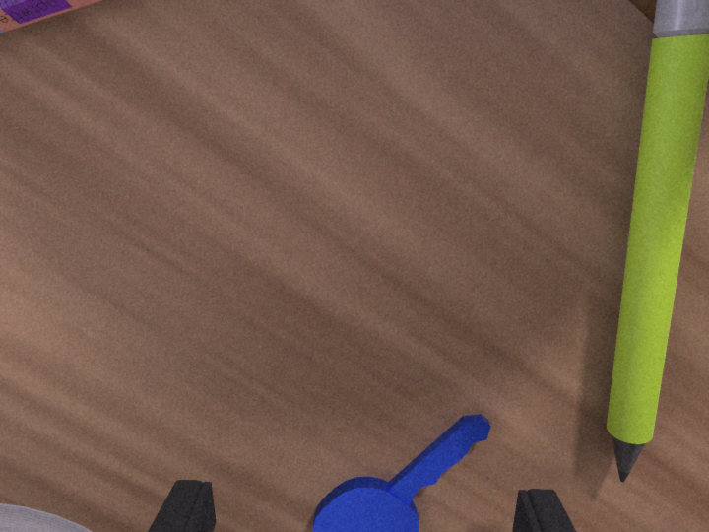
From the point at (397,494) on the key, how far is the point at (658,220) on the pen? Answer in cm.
8 cm
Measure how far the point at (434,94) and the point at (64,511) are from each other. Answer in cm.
12.7 cm
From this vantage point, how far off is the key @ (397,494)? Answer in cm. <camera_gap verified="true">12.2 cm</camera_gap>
12.2 cm
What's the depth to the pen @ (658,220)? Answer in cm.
9.5 cm
